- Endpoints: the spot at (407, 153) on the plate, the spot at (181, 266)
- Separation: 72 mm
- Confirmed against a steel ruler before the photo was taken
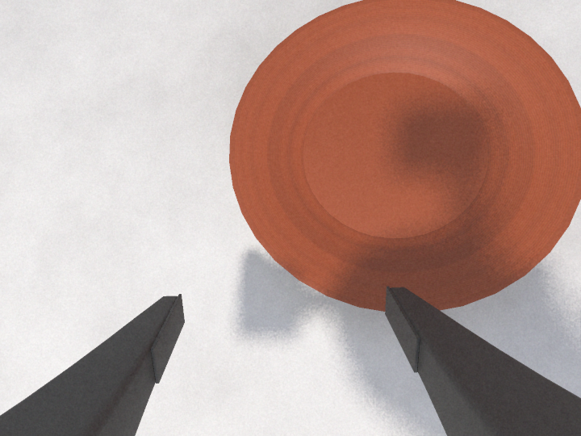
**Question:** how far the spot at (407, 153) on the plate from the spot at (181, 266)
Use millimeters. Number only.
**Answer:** 72

